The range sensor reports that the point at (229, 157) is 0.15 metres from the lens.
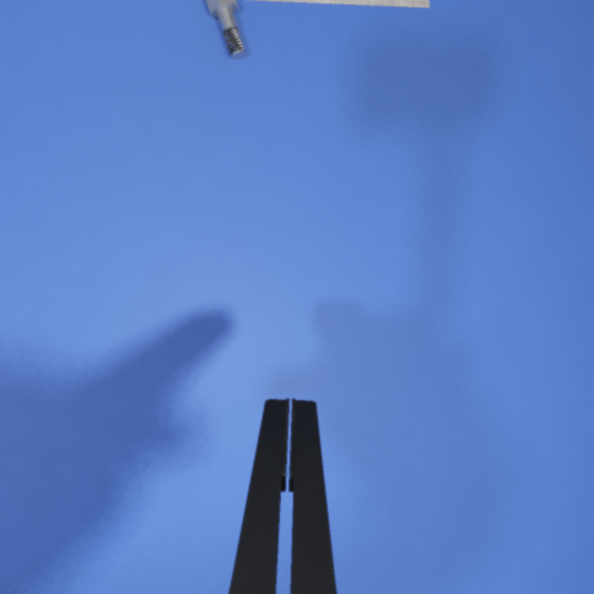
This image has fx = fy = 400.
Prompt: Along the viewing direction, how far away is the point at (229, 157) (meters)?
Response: The depth is 0.15 metres.

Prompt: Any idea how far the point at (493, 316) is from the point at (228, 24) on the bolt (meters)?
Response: I get 0.17 metres.

